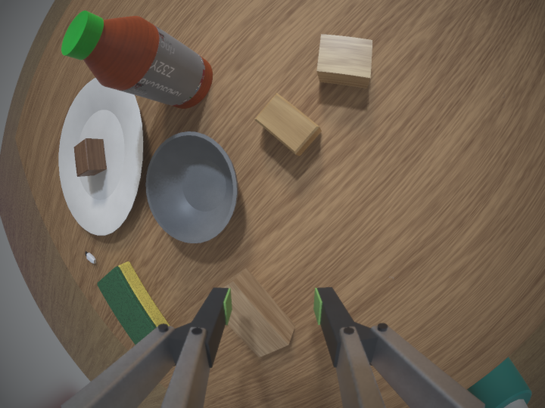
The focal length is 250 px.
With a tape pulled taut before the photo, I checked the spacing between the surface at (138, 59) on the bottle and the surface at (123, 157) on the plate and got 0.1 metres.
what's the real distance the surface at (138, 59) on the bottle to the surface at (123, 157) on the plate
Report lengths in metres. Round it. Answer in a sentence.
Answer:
Going straight from the surface at (138, 59) on the bottle to the surface at (123, 157) on the plate covers 0.1 metres.
